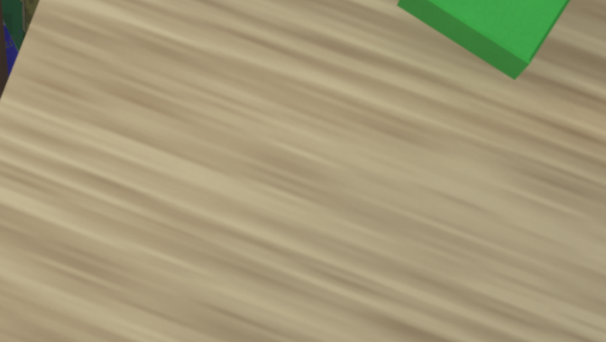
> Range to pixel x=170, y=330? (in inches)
It's 16.8 in away.
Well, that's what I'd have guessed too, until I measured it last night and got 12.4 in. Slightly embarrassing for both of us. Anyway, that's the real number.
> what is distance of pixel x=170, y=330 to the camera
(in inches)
It's 12.4 in.
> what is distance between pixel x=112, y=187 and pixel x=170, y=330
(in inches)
1.1 in
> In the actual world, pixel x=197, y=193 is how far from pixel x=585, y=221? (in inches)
It comes to 2.8 in.
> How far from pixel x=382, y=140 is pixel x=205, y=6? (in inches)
It comes to 1.6 in.
